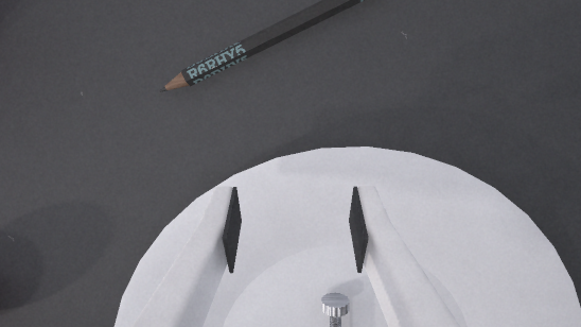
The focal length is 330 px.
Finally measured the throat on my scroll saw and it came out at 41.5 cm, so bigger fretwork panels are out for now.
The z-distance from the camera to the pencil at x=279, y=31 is 15.4 cm.
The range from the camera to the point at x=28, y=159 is 17.2 cm.
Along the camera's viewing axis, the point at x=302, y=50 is 16.3 cm out.
